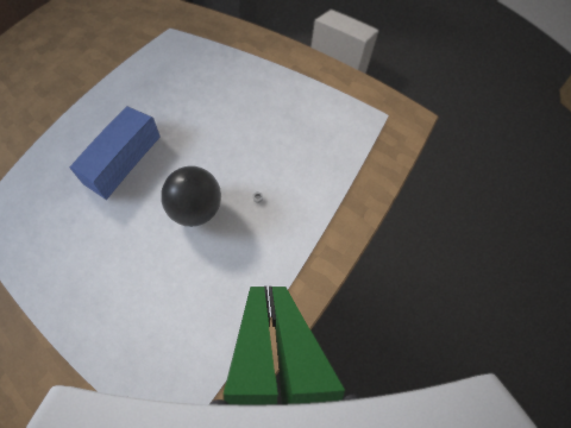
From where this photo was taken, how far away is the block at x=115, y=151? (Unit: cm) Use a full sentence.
The distance between the lens and the block at x=115, y=151 is 29.5 centimetres.
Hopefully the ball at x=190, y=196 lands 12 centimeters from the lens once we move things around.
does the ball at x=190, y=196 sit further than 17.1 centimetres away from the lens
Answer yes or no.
yes
